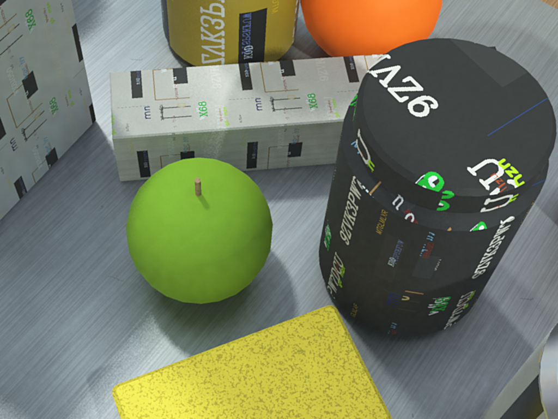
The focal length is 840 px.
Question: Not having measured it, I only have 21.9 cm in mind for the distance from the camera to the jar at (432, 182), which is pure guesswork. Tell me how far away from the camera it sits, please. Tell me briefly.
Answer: Depth: 28.6 cm.

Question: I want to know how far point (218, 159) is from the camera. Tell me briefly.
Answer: The camera is 41.6 cm from point (218, 159).

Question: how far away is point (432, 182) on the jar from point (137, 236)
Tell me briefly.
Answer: The distance is about 13.3 cm.

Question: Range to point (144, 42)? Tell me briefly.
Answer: 47.1 cm from the camera.

